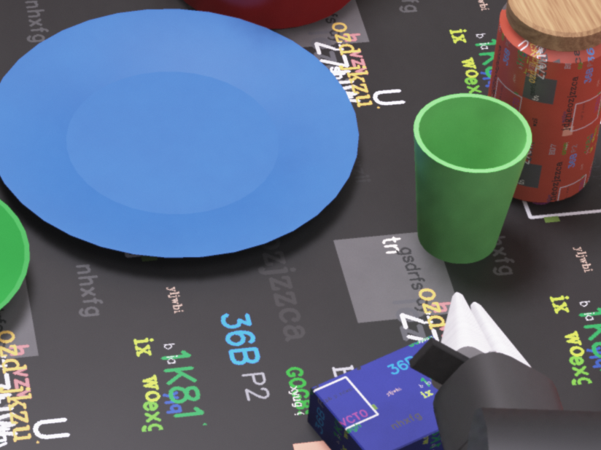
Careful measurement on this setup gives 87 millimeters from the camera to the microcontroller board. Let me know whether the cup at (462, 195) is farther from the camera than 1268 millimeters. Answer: Yep.
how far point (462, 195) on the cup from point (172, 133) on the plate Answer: The distance is about 218 millimeters.
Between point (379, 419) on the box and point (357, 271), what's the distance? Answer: That's roughly 152 millimeters.
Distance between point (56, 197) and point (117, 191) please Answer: The distance is about 42 millimeters.
